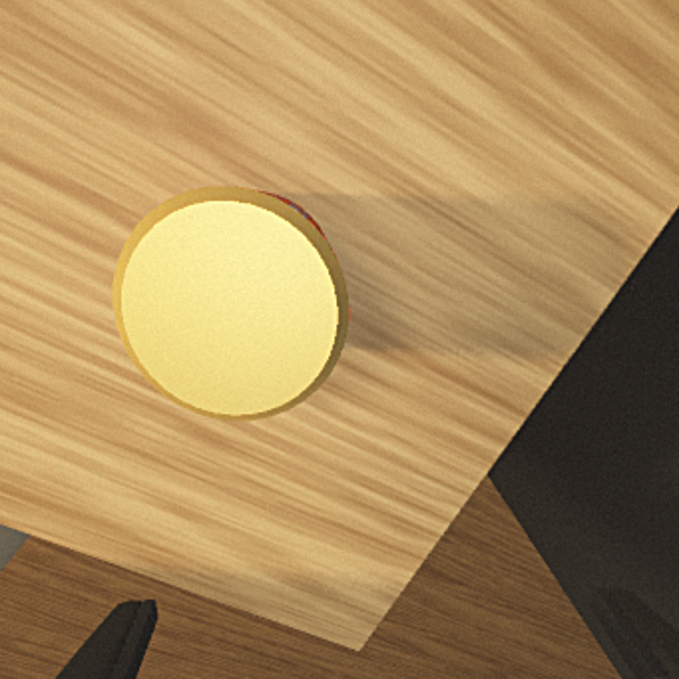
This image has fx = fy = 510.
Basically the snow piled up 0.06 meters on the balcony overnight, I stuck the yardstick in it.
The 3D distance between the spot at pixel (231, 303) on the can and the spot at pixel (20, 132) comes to 0.16 meters.
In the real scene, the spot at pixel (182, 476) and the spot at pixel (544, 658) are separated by 1.58 meters, point to point.
